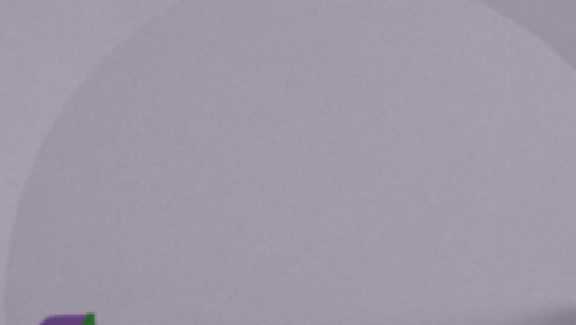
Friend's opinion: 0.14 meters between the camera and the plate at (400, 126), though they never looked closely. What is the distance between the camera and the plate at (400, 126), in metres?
Along the camera's viewing axis, the plate at (400, 126) is 0.138 meters out.
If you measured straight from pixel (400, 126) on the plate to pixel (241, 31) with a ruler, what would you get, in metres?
The 3D distance between pixel (400, 126) on the plate and pixel (241, 31) comes to 0.038 meters.
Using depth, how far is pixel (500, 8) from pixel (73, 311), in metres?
A string stretched from pixel (500, 8) to pixel (73, 311) would measure 0.107 meters.
